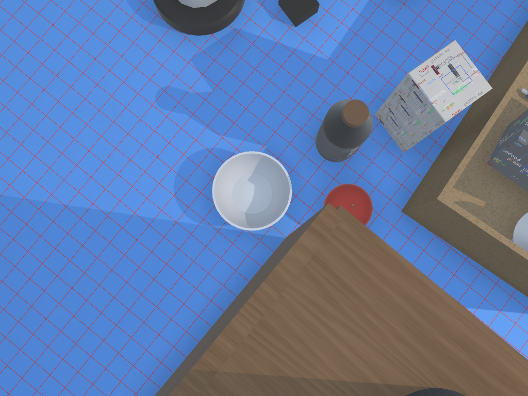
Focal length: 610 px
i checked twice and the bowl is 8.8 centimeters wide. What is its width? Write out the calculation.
Physical size ≈ 8.8 cm, as given
There's nothing to calculate: the width is 8.8 cm.
